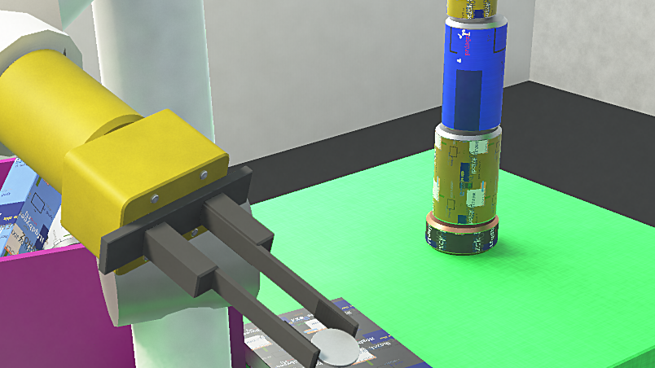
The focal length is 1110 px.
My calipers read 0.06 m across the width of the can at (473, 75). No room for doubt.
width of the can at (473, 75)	0.06 m
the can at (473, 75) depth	1.12 m
